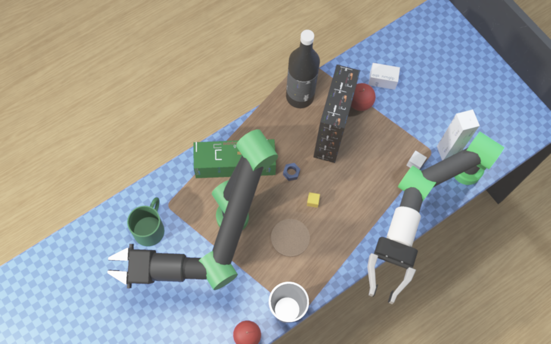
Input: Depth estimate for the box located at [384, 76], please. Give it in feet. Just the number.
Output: 6.2
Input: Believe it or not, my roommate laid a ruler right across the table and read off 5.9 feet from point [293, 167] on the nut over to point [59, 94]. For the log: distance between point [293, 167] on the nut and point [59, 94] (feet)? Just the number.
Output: 5.9
